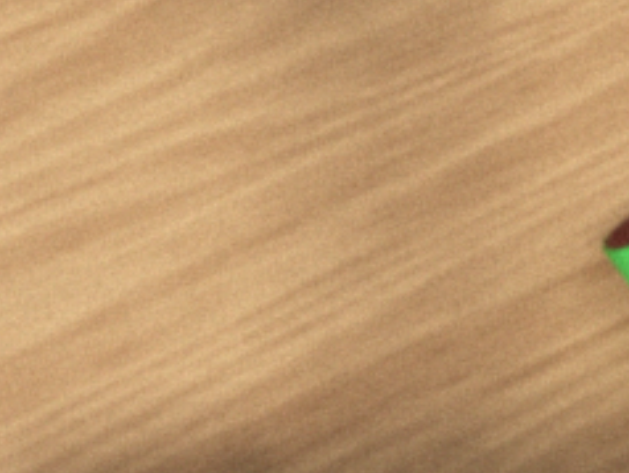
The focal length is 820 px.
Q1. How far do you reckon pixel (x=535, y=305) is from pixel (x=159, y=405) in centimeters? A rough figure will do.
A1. 7

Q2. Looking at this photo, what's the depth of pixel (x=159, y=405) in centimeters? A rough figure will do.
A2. 14

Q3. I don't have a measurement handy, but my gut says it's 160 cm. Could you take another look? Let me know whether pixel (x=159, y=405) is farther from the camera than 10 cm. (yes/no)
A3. yes

